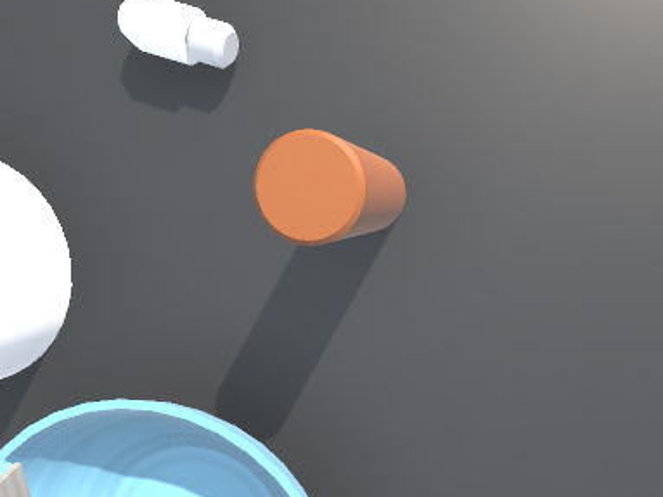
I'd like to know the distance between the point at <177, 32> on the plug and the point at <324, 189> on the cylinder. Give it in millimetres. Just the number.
99
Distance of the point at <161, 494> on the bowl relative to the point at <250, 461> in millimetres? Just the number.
42
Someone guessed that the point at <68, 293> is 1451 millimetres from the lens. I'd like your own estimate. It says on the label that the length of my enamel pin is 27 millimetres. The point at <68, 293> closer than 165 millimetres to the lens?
no
